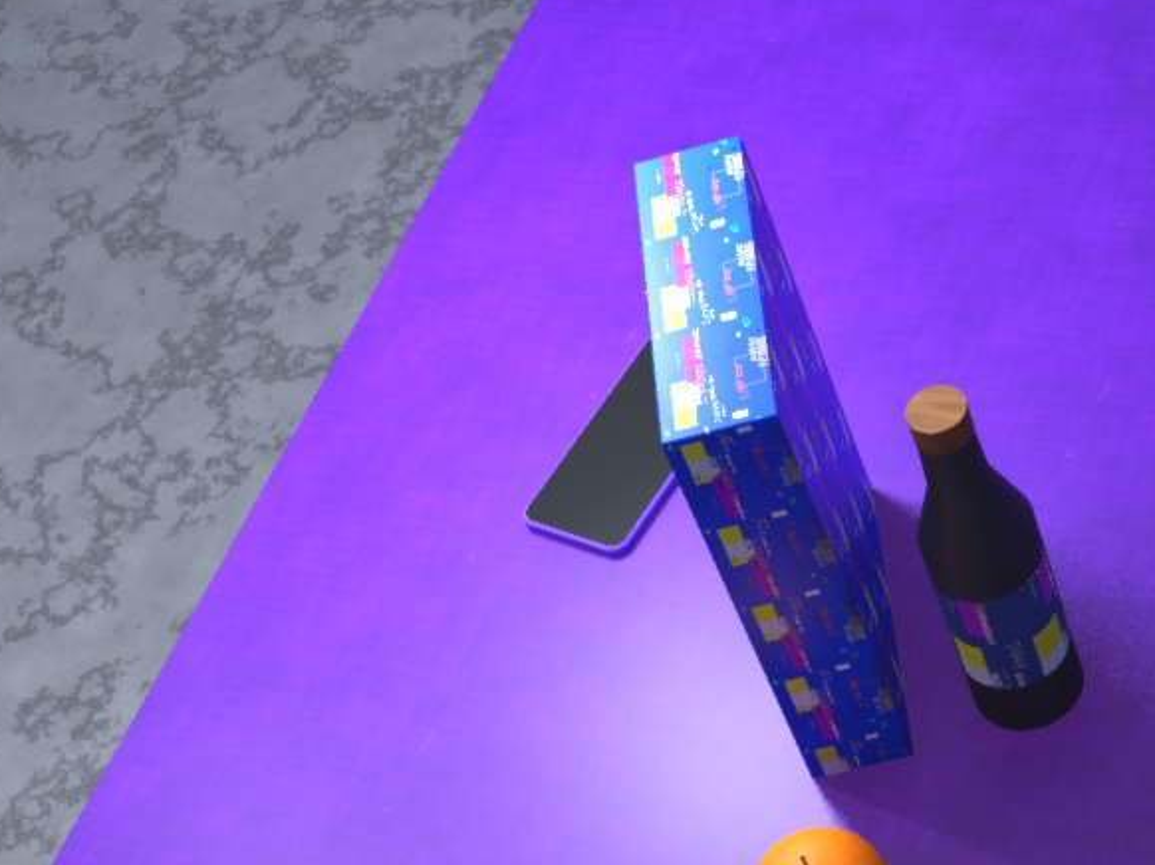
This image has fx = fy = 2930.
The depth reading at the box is 1.37 metres.
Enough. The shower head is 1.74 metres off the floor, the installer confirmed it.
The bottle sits 1.45 metres from the camera.
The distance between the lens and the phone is 1.75 metres.
